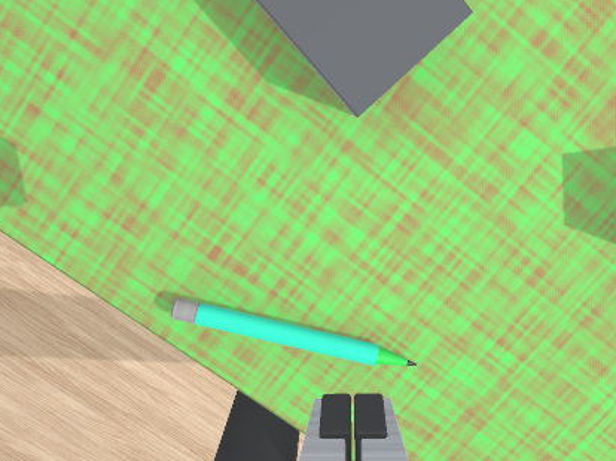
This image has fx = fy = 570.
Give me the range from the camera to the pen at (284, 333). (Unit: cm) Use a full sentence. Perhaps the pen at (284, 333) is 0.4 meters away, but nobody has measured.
The distance from the camera to the pen at (284, 333) is 25.1 cm.
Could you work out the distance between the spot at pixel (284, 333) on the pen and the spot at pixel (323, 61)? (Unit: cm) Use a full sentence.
The distance from the spot at pixel (284, 333) on the pen to the spot at pixel (323, 61) is 11.6 cm.
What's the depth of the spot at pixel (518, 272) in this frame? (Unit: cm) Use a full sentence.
The depth at the spot at pixel (518, 272) is 25 cm.
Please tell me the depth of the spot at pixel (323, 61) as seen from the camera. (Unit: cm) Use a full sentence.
The camera is separated from the spot at pixel (323, 61) by 20.1 cm.
